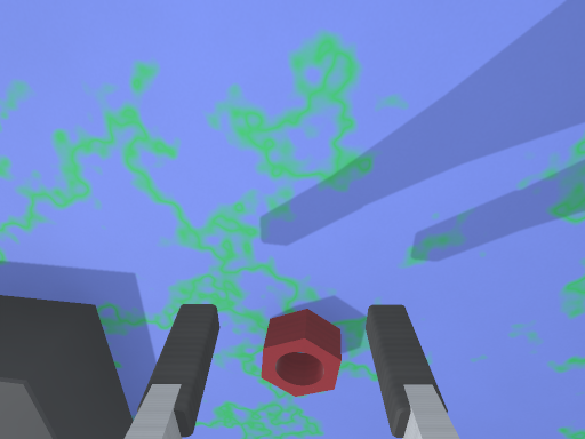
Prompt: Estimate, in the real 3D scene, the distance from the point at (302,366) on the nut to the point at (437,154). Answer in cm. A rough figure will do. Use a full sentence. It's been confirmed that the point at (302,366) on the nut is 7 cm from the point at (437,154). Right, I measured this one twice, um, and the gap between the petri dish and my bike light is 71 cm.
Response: Measured in 3D, the distance from the point at (302,366) on the nut to the point at (437,154) is 7 cm.

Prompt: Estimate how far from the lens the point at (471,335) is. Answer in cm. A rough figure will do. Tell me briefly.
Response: The point at (471,335) is at a depth of 9 cm.

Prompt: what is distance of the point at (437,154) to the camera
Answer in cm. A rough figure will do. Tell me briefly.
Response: The point at (437,154) is at a depth of 7 cm.

